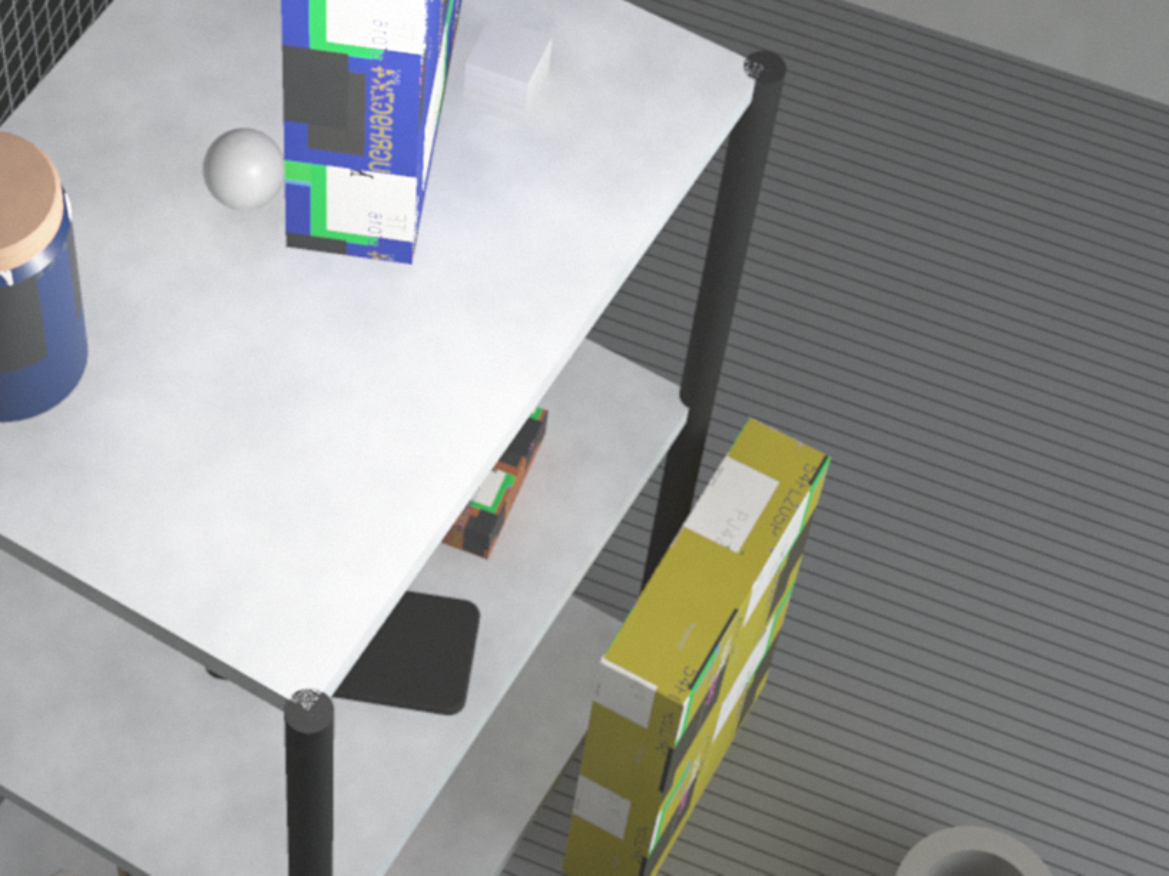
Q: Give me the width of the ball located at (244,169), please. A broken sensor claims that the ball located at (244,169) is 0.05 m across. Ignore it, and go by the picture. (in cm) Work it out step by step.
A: Depth ≈ 132.4 cm
Edge pixels: (202, 168), (282, 168)
Span in the image = 282 - 202 = 80 px
Focal length ≈ 2780 px
Physical span = depth · span in the image / focal length = 132.4 · 80 / 2780 = 3.8 cm
